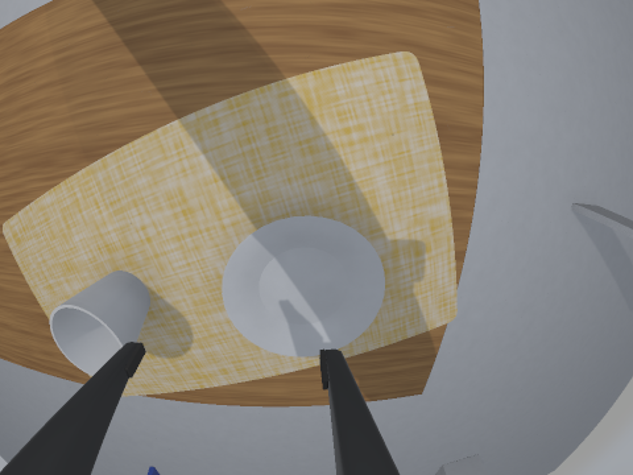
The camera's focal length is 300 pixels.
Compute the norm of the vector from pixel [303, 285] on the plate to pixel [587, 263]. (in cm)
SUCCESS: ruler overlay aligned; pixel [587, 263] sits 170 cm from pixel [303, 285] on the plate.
170 cm.
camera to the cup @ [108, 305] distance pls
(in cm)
About 20.6 cm.
